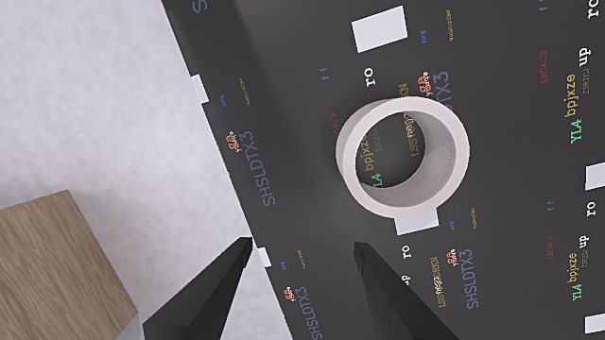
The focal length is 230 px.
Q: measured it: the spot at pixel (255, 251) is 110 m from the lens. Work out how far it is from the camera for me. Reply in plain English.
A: Roughly 113.5 cm. The 110 m figure must have the wrong number or unit.
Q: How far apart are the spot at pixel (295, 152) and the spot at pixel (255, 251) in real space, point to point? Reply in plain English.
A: Straight line: 102.4 cm.
